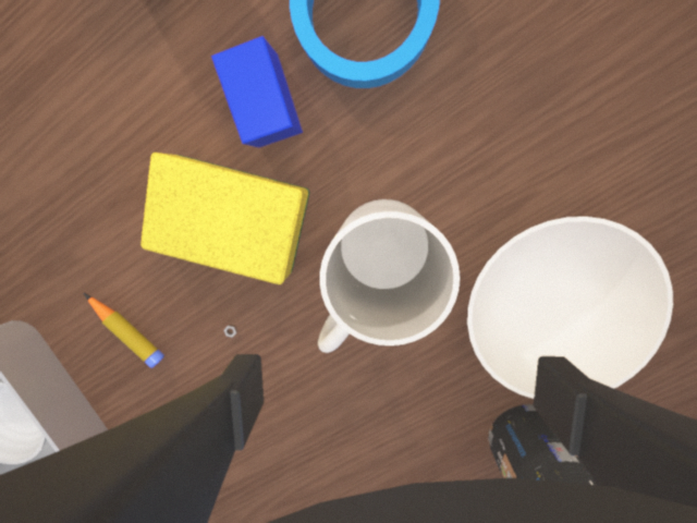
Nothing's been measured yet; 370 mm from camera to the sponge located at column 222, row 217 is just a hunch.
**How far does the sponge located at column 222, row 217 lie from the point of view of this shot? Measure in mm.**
270 mm.

